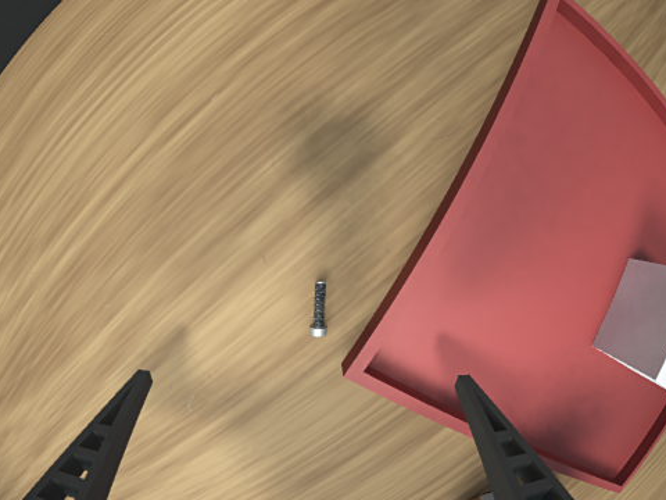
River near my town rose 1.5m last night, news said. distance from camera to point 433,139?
Looks like 0.151m.
